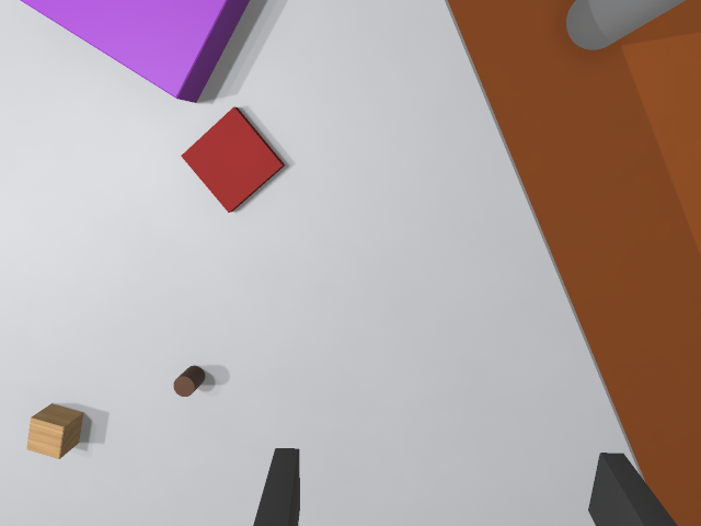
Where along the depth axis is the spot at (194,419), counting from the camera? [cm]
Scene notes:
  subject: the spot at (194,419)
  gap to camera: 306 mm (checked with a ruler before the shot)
30.6 centimeters

